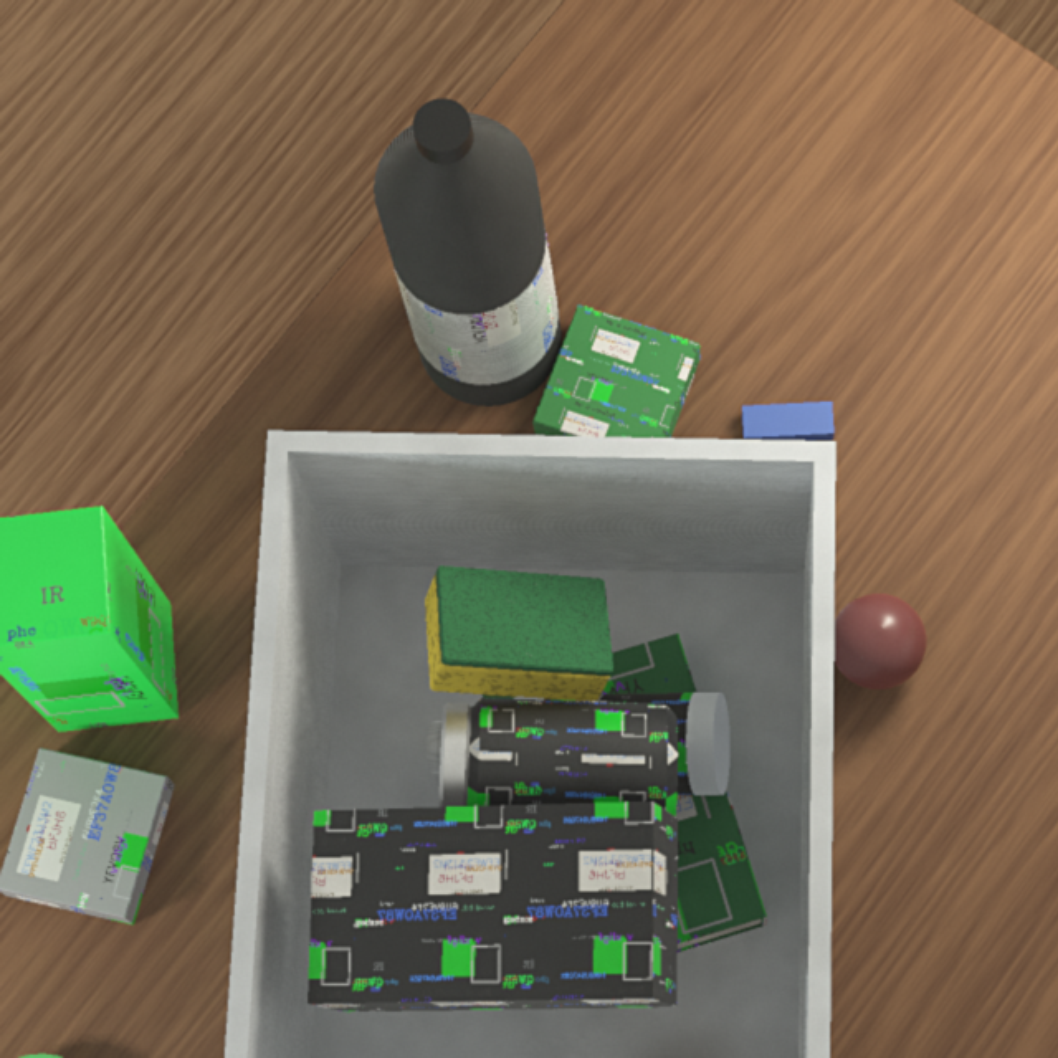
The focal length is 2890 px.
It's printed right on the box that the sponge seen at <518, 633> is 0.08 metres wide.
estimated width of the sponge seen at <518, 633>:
0.08 metres.
